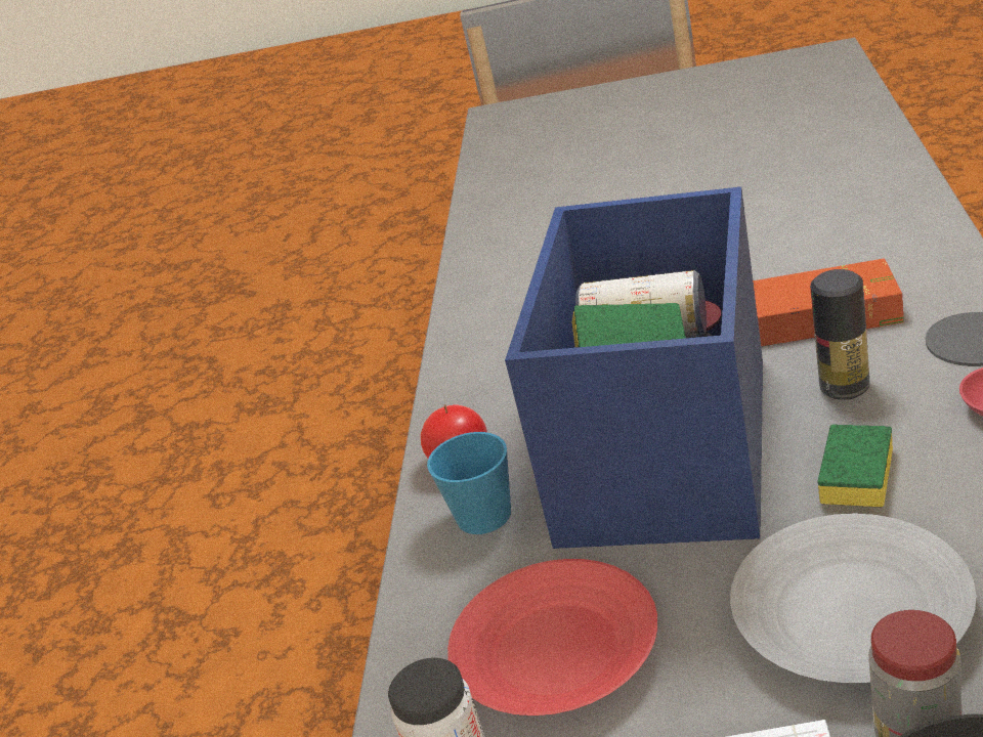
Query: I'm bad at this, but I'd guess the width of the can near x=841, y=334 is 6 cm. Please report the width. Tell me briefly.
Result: Width-wise, the can near x=841, y=334 comes in at 5 cm.
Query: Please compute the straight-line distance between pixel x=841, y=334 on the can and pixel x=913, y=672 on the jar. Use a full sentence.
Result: Taking depth into account, pixel x=841, y=334 on the can and pixel x=913, y=672 on the jar are 47.1 cm apart.
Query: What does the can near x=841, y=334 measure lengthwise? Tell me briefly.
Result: Along its longest axis, the can near x=841, y=334 measures 14 cm.
